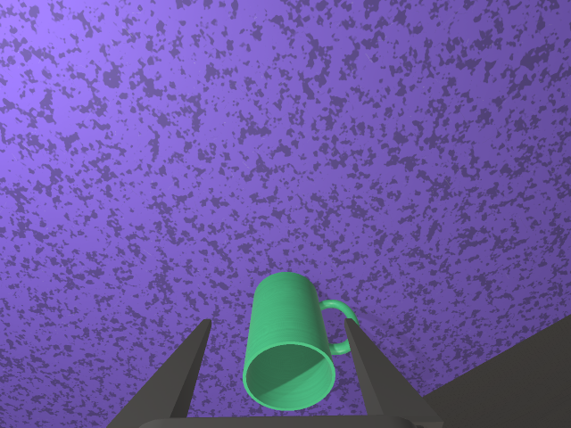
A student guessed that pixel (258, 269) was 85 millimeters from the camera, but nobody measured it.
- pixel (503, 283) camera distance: 348 millimeters
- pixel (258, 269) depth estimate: 330 millimeters
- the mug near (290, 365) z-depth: 296 millimeters
